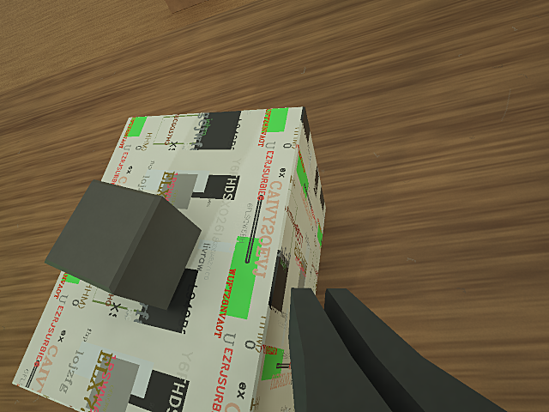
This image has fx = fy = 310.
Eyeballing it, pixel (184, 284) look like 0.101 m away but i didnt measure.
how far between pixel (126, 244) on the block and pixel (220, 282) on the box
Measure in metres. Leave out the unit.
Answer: 0.033
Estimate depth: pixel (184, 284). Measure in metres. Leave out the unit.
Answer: 0.103
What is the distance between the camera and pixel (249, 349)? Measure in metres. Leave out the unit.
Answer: 0.089
